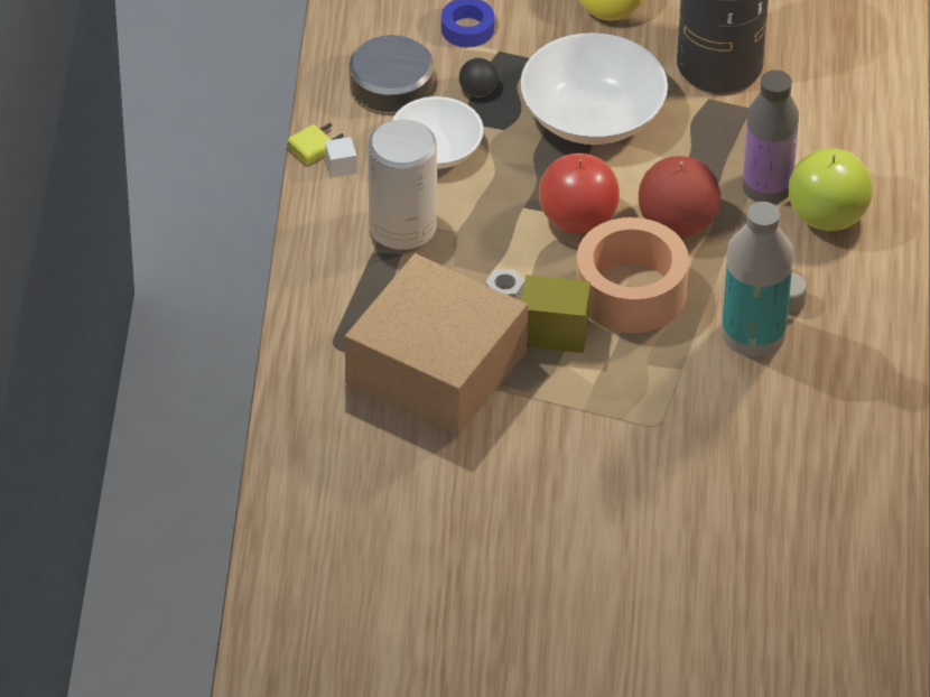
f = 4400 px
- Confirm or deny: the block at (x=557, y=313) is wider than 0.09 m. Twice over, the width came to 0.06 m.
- No
